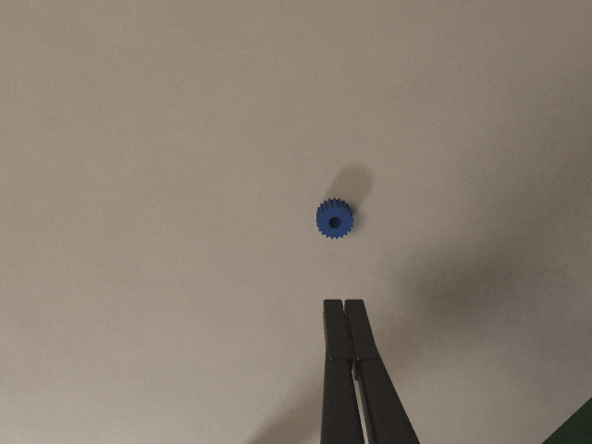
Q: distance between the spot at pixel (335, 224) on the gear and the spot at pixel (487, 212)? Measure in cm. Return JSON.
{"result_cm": 11.9}
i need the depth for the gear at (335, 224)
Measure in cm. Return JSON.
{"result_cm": 24}
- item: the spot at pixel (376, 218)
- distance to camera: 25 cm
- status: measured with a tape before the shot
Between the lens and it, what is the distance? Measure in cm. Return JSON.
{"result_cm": 25}
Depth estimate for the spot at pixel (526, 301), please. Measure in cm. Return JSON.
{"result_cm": 27.6}
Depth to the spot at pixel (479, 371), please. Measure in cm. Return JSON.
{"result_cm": 31.7}
